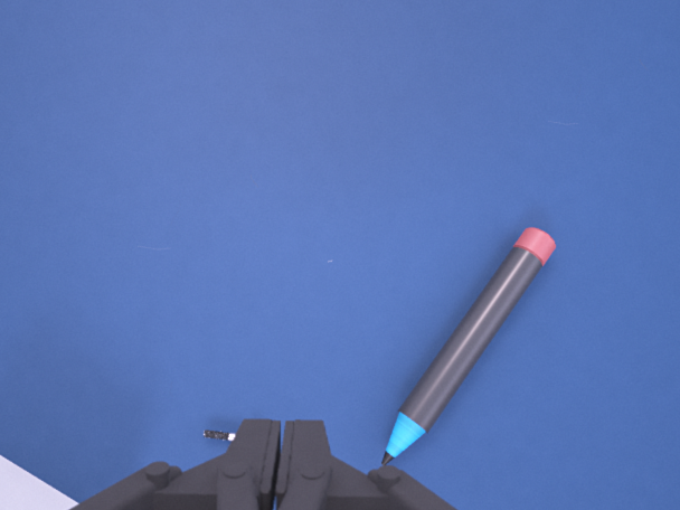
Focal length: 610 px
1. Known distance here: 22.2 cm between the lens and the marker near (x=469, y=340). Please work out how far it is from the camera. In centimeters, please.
22.2
